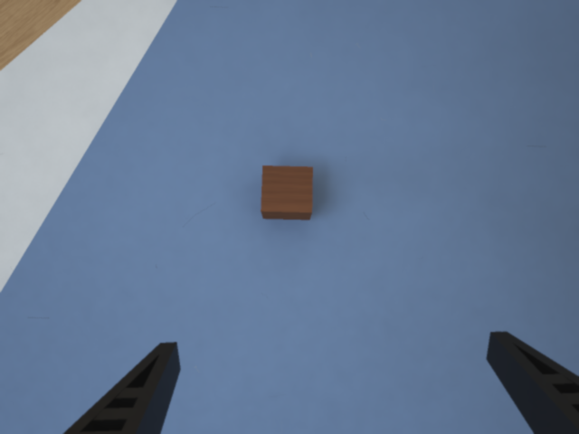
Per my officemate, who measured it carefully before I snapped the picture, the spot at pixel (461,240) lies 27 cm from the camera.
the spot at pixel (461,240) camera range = 27 cm.
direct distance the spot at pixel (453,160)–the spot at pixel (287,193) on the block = 11.9 cm.
